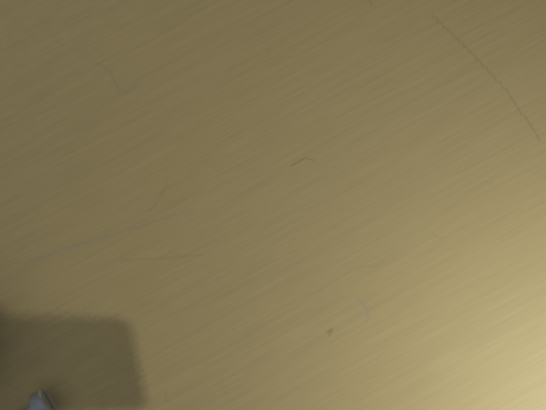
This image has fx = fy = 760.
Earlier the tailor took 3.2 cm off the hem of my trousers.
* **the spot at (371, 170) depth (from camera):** 30 cm
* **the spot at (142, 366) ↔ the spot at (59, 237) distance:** 6.1 cm
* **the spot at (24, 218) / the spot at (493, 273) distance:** 18.6 cm
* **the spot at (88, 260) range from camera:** 29.9 cm
